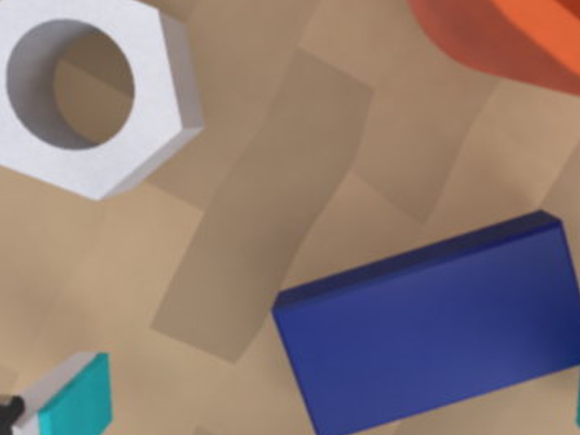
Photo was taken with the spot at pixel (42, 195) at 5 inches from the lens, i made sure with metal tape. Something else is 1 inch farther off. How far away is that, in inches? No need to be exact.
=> 6 inches.
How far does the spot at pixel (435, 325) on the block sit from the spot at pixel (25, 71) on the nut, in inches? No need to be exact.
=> 3 inches.
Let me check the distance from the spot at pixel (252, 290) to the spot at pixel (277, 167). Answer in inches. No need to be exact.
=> 1 inch.
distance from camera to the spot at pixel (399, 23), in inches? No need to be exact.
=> 5 inches.
